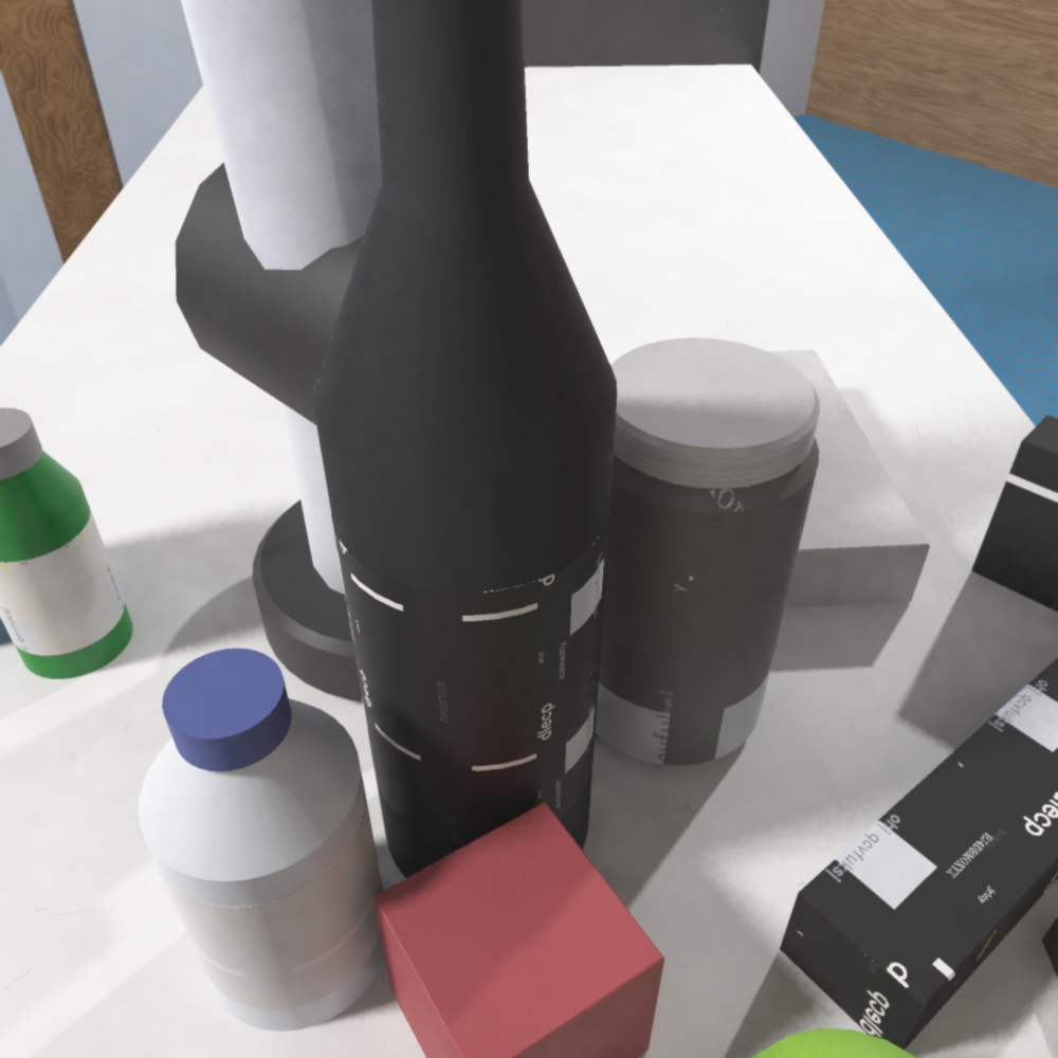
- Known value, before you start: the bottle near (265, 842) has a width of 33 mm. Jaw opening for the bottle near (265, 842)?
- 33 mm
